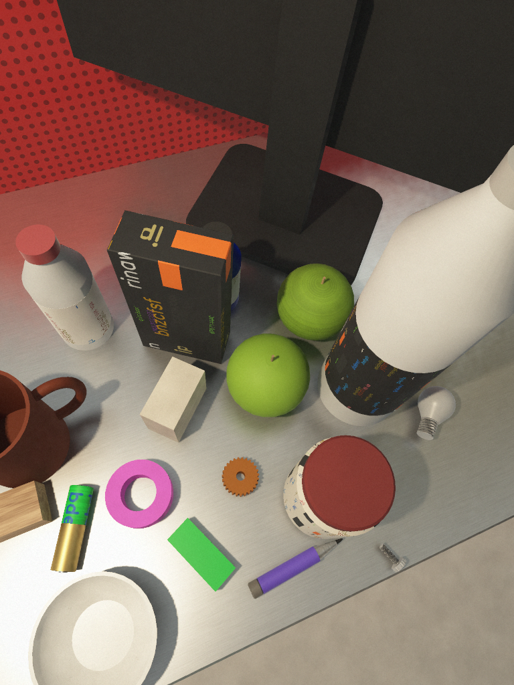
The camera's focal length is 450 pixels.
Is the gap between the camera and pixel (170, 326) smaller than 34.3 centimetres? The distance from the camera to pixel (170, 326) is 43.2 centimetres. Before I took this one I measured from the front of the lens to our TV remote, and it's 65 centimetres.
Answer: No.
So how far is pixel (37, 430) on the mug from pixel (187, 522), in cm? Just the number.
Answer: 15.2
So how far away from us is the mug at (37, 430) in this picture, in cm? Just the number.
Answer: 36.9
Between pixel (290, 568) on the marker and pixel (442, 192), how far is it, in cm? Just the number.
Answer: 51
